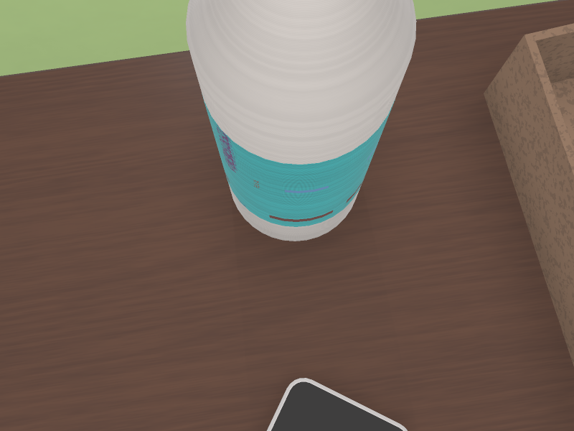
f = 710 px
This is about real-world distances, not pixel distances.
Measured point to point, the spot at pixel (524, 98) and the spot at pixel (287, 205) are 14.5 centimeters apart.
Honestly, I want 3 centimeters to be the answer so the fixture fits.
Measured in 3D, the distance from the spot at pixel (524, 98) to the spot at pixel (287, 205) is 14.5 centimeters.
